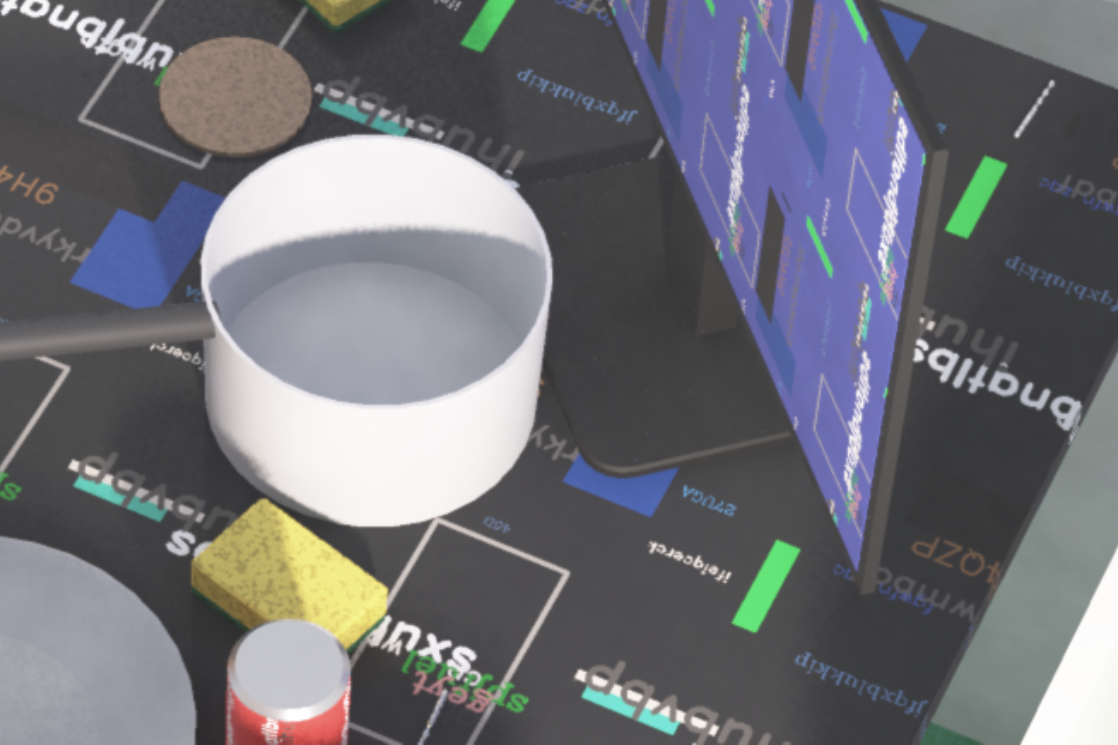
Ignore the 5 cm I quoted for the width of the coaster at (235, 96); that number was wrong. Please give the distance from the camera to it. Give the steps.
Actual span ≈ 9.2 cm
Opposite edges: (159, 97), (310, 97)
Span in the image = 310 - 159 = 151 px
Focal length ≈ 5630 px
Depth = focal length × actual span / span in the image = 5630 × 9.2 / 151 = 343.0 cm
